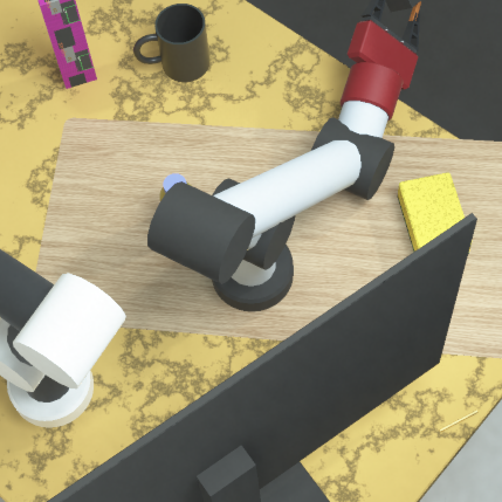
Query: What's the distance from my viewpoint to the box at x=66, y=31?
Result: 1.67 meters
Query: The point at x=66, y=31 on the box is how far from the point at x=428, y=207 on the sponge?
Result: 0.54 meters
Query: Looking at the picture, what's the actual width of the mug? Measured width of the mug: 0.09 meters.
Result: 0.09 meters
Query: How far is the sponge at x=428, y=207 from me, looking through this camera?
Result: 1.64 meters
